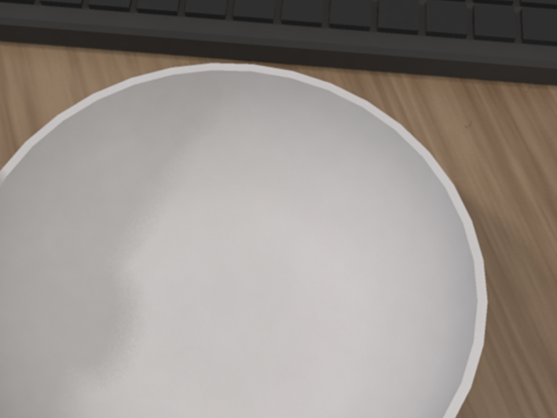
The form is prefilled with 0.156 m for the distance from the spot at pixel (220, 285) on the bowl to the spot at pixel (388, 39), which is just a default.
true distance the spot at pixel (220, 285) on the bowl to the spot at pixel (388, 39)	0.121 m
